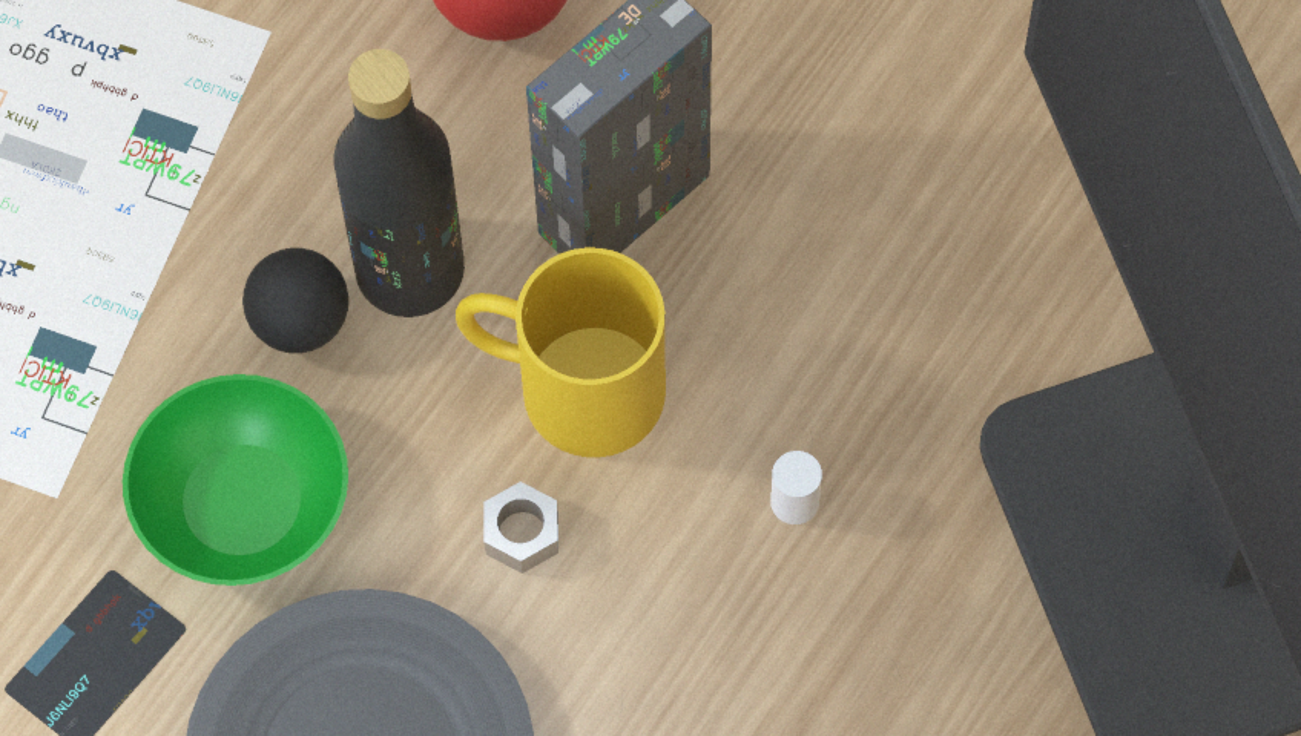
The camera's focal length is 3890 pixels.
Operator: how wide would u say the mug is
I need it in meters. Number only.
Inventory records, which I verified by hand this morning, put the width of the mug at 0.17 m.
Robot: 0.17
